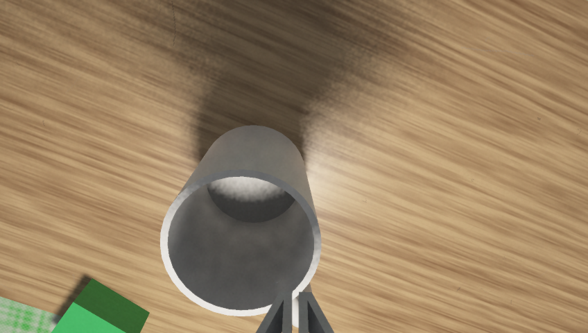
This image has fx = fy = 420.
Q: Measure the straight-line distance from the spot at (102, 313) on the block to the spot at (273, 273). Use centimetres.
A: ~13.1 centimeters
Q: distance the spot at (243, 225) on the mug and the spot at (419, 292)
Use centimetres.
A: ~13.4 centimeters
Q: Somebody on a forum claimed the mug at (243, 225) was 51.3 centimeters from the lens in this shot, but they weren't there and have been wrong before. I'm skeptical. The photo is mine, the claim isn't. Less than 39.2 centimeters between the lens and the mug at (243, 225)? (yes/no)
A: yes
